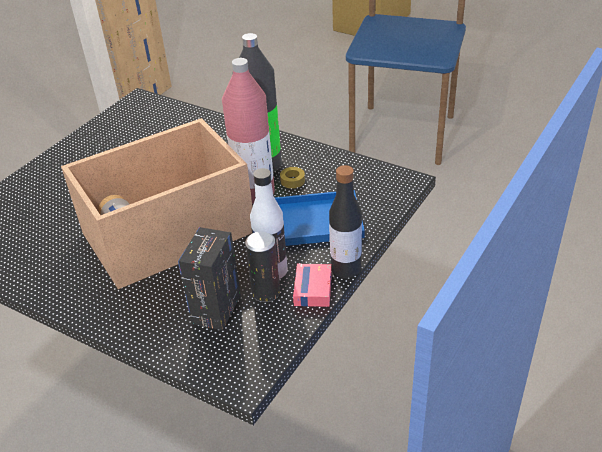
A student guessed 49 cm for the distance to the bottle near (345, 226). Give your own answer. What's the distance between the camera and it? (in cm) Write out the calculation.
Actual size ~ 5.8 cm
Opposite edges: (329, 221), (361, 221)
Size in the image = 361 - 329 = 32 px
Focal length ~ 740 px
Depth = focal length * actual size / size in the image = 740 * 5.8 / 32 = 134.1 cm
